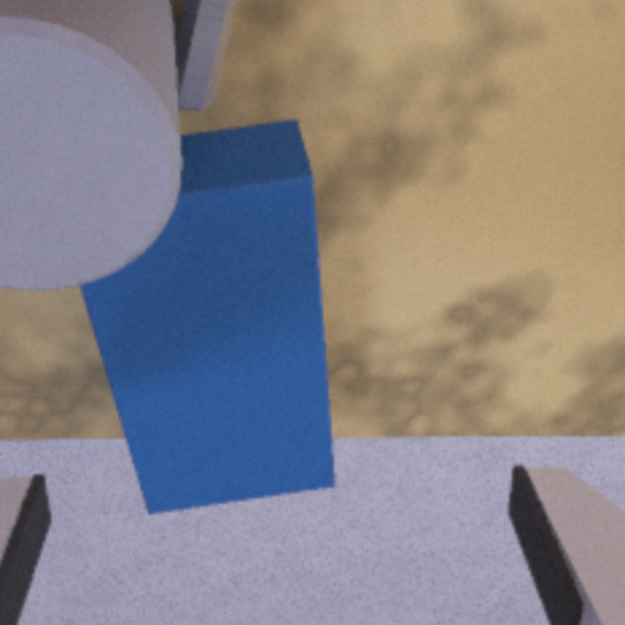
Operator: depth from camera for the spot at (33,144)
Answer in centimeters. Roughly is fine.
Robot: Roughly 10cm
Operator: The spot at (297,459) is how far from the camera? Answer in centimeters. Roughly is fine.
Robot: Roughly 18cm
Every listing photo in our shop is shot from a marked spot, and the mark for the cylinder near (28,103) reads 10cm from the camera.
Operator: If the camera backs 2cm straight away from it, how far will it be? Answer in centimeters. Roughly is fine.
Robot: 12cm
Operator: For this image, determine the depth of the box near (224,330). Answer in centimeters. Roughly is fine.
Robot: Roughly 16cm
